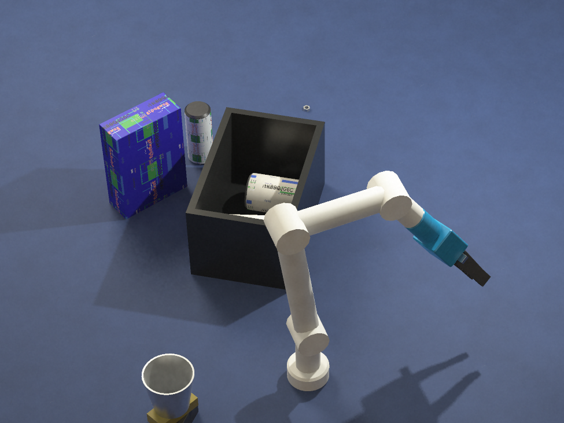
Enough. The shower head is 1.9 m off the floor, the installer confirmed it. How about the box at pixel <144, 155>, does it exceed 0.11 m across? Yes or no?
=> yes
